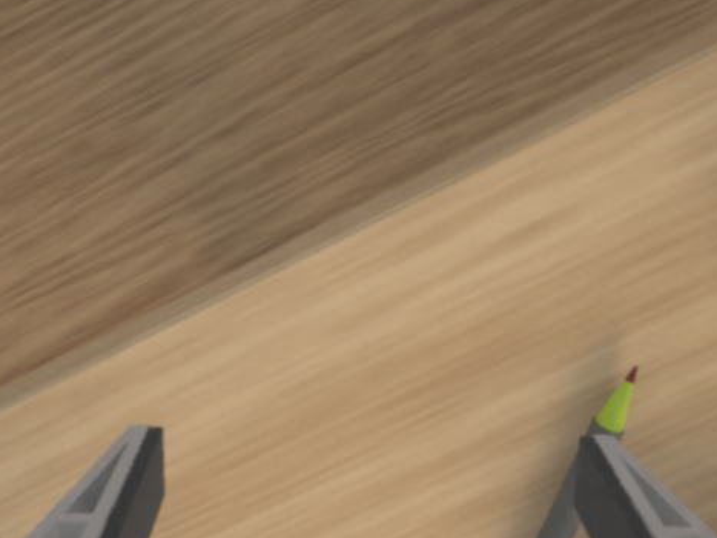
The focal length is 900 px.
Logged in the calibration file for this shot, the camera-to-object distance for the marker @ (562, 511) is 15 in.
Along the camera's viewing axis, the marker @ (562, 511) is 15 in out.
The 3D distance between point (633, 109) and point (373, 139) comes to 34.2 in.
